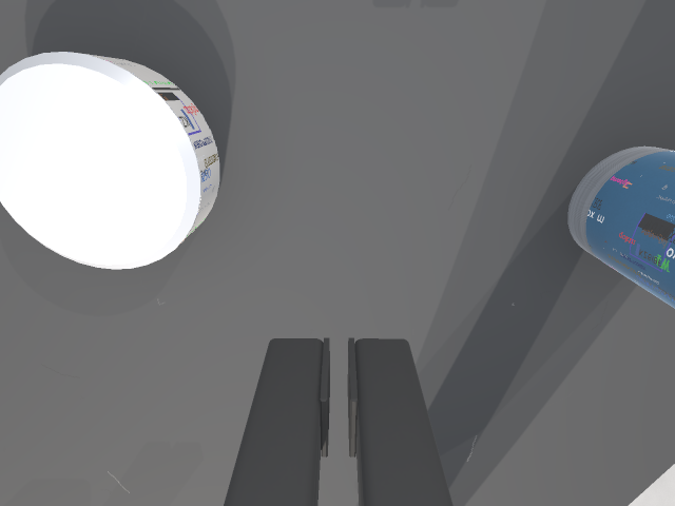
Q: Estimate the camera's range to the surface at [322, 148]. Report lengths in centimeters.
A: 17.4
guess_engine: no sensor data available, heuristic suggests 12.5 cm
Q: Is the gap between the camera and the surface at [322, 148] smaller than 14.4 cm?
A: no
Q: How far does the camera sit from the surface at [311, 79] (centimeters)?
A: 16.3
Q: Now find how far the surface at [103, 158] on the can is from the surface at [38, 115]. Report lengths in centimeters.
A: 2.5
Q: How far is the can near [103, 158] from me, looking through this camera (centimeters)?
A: 14.2
